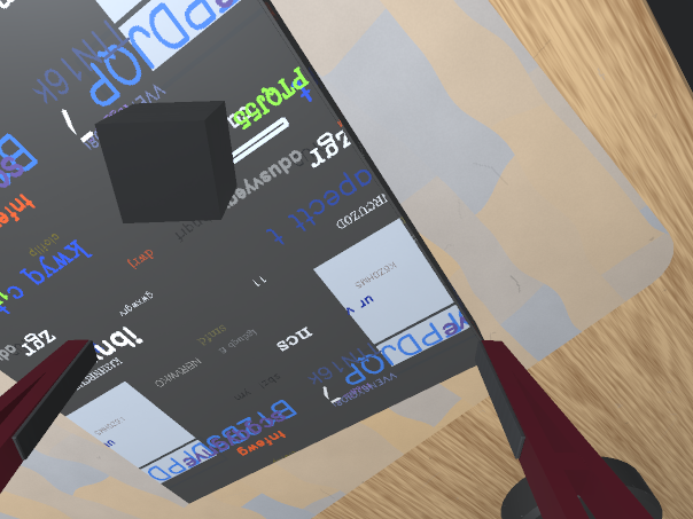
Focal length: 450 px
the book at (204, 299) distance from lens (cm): 17.2
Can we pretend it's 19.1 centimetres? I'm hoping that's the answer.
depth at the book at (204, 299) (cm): 17.2
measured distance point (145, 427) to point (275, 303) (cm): 9.2
